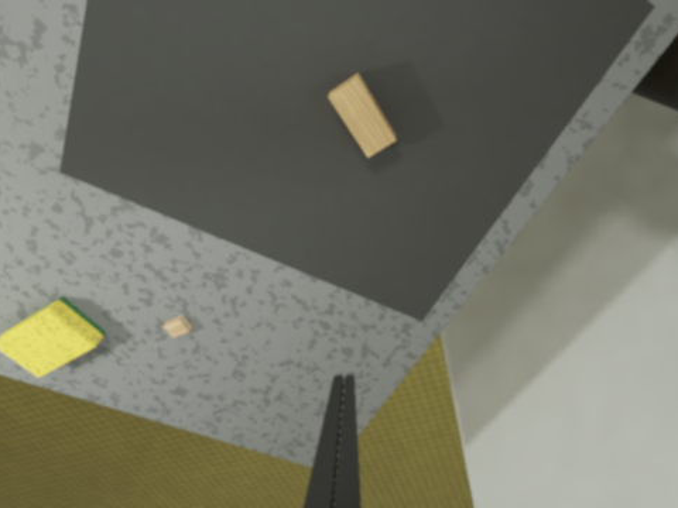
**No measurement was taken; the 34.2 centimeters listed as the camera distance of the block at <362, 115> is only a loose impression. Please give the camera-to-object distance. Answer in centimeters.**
38.9 centimeters.

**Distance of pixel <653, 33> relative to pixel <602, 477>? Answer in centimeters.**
Straight line: 55.3 centimeters.

